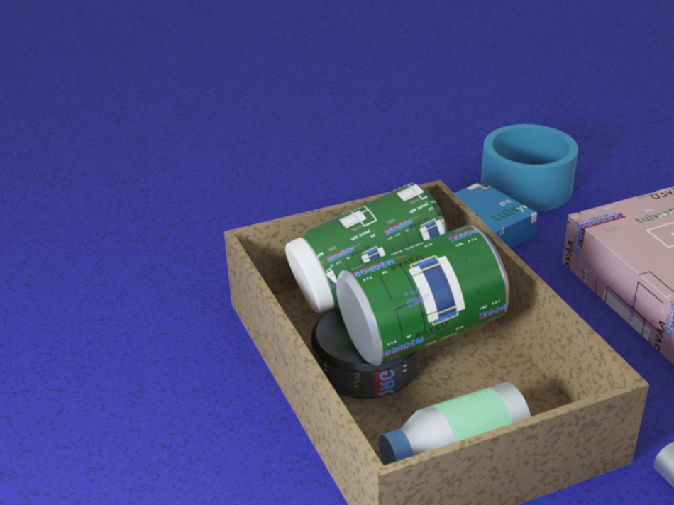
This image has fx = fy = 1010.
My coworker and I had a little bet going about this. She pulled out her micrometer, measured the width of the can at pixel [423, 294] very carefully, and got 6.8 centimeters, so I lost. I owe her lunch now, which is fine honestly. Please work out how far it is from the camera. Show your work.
Actual size ≈ 6.8 cm (from the question)
Edge pixels: (405, 247), (442, 340)
Size in pixels = √((442 − 405)² + (340 − 247)²) = 100 px
Depth = focal length × actual size ÷ size in pixels = 1010 × 6.8 ÷ 100 = 68.7 cm
